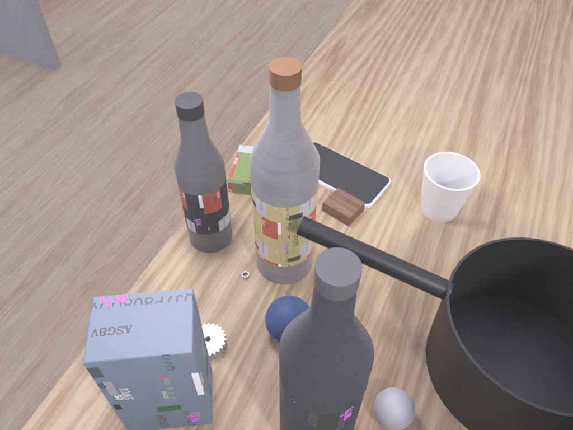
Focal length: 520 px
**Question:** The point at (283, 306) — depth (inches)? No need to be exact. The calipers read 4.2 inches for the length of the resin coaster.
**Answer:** 23 inches

